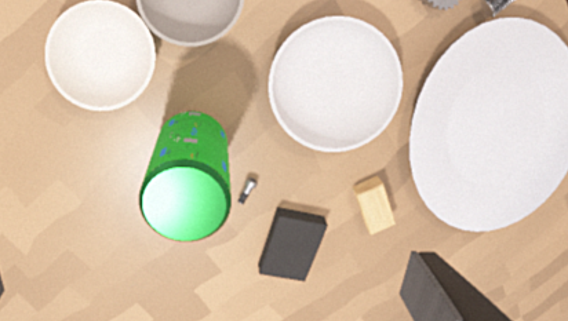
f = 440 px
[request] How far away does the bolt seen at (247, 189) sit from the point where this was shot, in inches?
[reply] 16.8
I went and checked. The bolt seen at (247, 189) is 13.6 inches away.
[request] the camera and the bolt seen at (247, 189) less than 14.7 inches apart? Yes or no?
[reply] yes
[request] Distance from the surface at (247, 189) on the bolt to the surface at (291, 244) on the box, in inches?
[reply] 2.4
